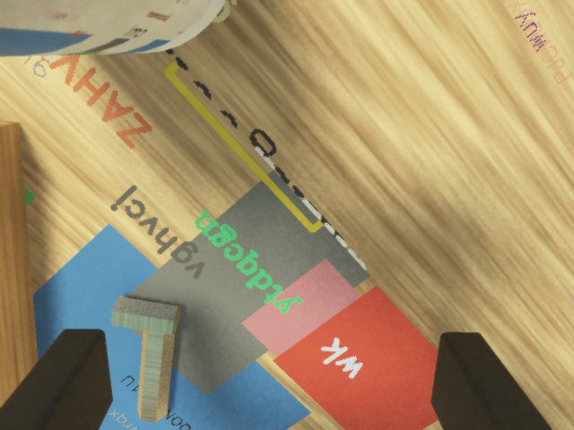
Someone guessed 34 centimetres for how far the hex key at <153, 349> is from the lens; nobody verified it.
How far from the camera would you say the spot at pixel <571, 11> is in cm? Approx. 11.1 centimetres.
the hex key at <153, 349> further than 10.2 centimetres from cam Yes.
